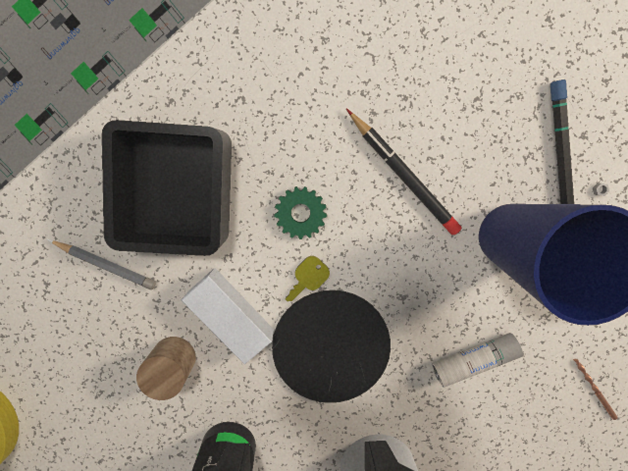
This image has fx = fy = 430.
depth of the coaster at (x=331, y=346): 35.9 cm
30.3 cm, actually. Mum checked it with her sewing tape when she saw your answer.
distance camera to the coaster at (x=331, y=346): 30.3 cm
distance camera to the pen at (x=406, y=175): 27.8 cm
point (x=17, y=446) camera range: 31.3 cm
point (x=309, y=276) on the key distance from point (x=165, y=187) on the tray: 11.2 cm
